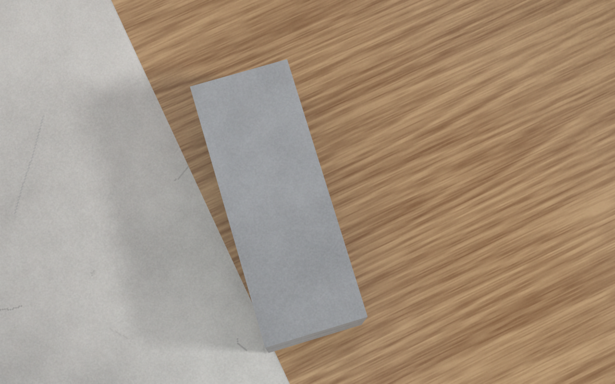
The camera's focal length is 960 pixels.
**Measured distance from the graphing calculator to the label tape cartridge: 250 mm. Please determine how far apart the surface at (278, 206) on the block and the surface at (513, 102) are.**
Around 117 mm

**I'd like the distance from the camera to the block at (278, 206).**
Around 355 mm

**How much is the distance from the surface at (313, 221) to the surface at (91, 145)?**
Around 106 mm

